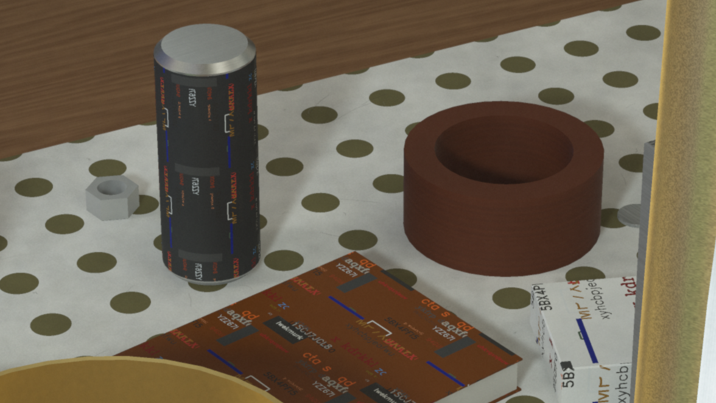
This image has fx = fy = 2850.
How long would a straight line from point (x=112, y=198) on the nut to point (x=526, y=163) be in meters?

0.23m

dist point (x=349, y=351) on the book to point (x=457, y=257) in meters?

0.12m

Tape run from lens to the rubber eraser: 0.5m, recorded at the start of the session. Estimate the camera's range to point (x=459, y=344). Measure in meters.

1.44m

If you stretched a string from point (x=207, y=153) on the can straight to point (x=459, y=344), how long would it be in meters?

0.17m

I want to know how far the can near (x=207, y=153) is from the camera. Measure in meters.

1.48m

